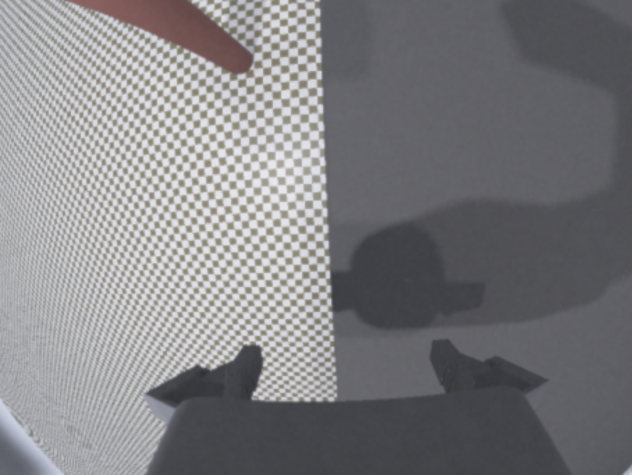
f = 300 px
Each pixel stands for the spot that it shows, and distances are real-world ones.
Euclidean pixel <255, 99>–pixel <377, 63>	88.1 cm
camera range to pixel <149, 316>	118.4 cm
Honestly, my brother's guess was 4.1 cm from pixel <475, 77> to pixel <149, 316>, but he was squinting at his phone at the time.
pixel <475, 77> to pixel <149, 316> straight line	140.6 cm
